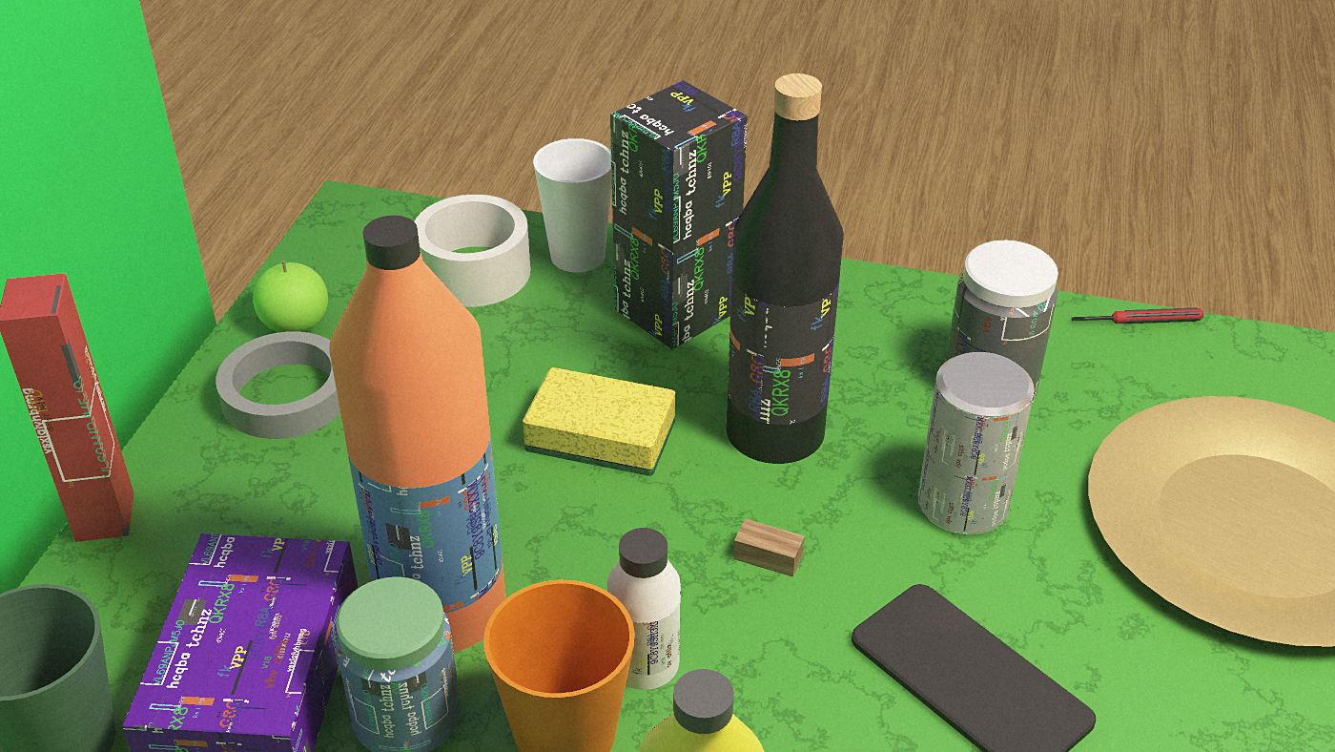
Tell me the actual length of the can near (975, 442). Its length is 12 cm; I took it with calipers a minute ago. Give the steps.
Physical size ≈ 12.0 cm (from the question)
So the length is 12.0 cm.
